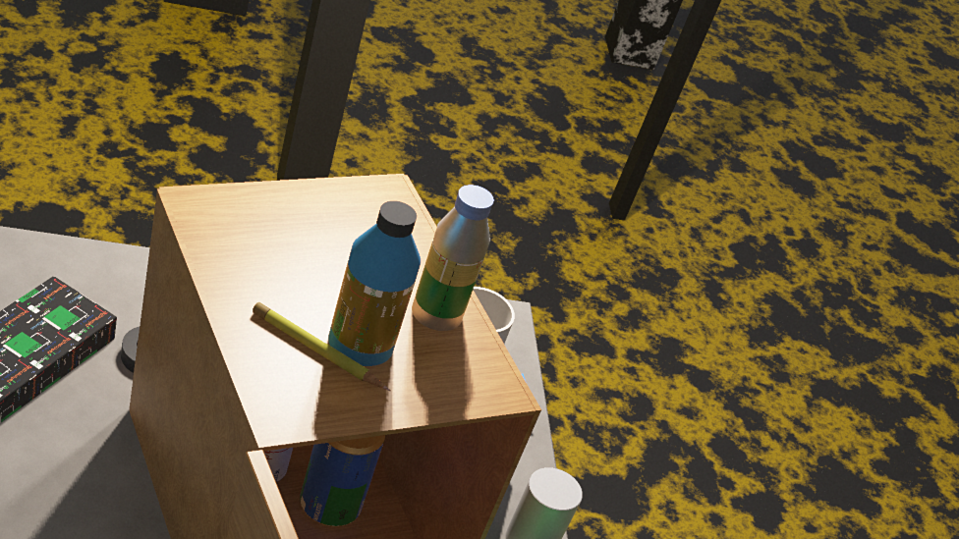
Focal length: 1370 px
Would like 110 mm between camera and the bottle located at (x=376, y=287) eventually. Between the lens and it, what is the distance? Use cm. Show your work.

Real size ≈ 5.6 cm
Opposite edges: (345, 272), (411, 292)
Size in the image = √((411 − 345)² + (292 − 272)²) = 69 px
Depth = focal length × real size / size in the image = 1370 × 5.6 / 69 = 111.2 cm
